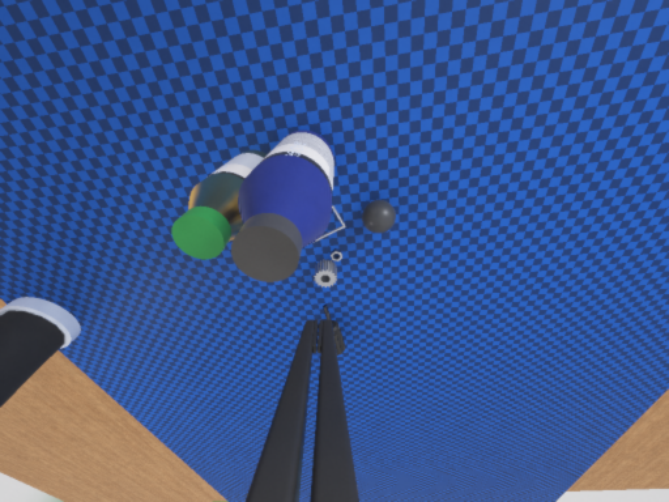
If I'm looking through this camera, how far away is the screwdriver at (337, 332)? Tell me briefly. I'd estimate 0.363 meters.
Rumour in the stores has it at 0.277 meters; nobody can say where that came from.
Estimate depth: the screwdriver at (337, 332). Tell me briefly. Roughly 0.363 meters from the viewpoint.
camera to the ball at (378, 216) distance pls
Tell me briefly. It's roughly 0.251 meters from the lens.
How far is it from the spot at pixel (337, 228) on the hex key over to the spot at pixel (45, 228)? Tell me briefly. About 0.338 meters.
